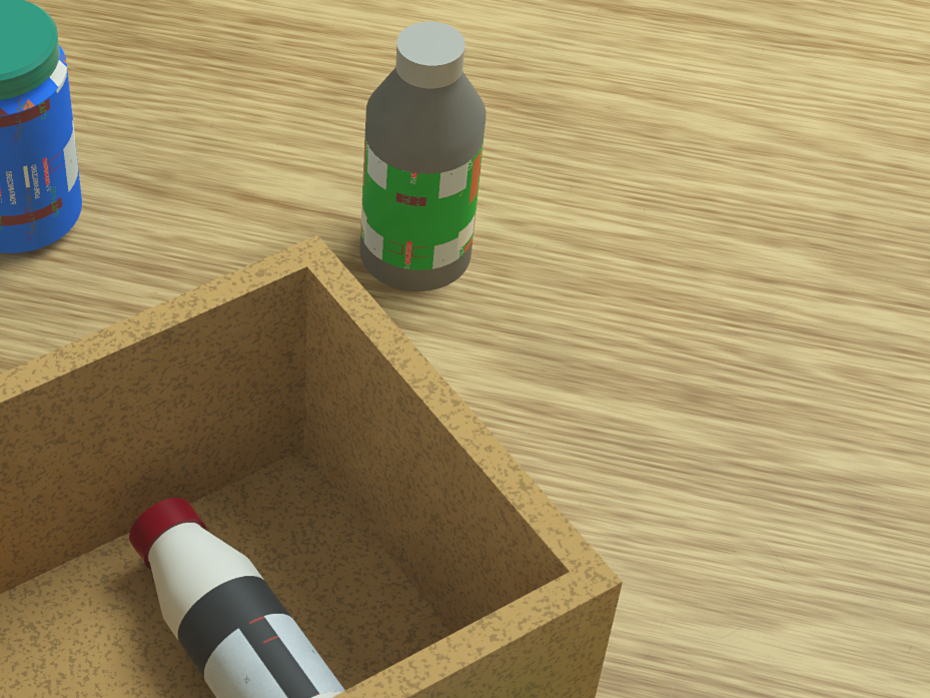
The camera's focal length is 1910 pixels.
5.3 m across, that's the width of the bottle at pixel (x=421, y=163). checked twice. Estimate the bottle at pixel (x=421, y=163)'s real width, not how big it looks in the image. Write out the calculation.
5.3 m can't be right, so I'll go by the picture.
Depth ≈ 86.9 cm
Endpoints: (364, 153), (480, 159)
Apparent span = sqrt((480 - 364)^2 + (159 - 153)^2) = 116 px
Real span = depth * apparent span / focal length = 86.9 * 116 / 1910 = 5.3 cm
